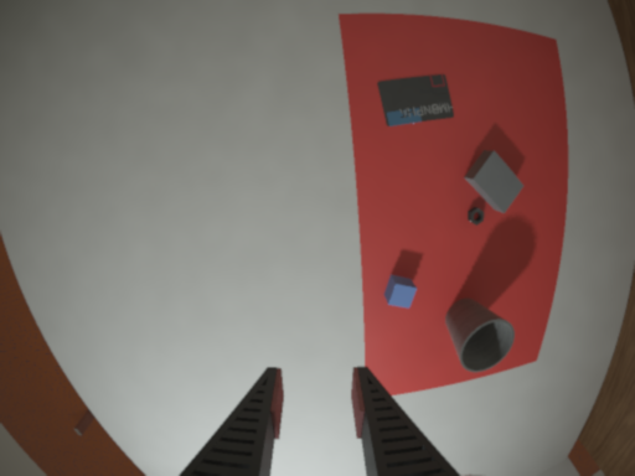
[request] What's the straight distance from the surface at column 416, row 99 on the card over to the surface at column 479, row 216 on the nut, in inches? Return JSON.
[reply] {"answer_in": 6.4}
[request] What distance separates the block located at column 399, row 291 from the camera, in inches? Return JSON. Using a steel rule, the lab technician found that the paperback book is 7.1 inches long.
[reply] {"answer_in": 13.6}
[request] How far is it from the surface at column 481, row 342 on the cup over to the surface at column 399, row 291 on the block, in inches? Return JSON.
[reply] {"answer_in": 5.9}
